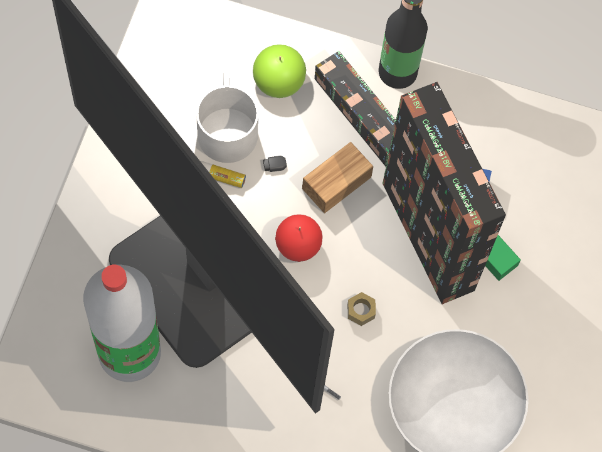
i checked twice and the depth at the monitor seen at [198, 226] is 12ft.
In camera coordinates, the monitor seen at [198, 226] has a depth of 12ft.
